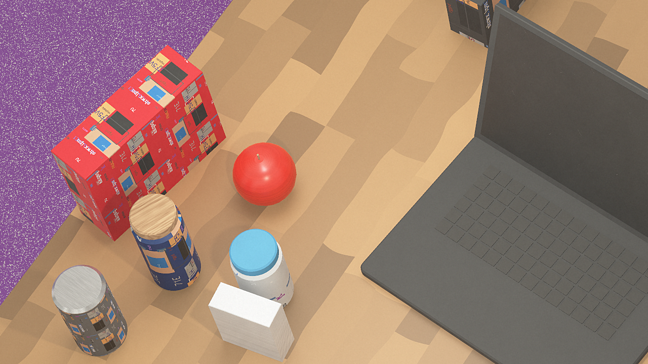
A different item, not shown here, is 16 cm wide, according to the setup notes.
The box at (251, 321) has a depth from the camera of 269 cm.
